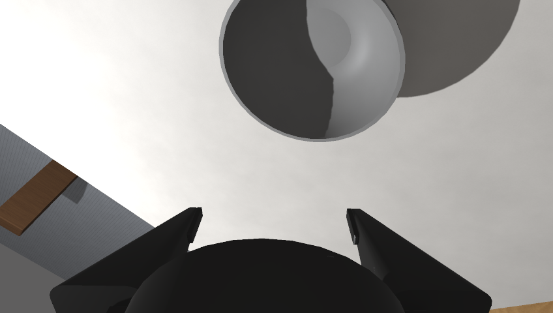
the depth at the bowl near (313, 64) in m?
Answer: around 0.27 meters
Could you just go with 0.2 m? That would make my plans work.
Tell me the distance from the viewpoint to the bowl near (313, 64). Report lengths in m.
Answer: around 0.27 meters
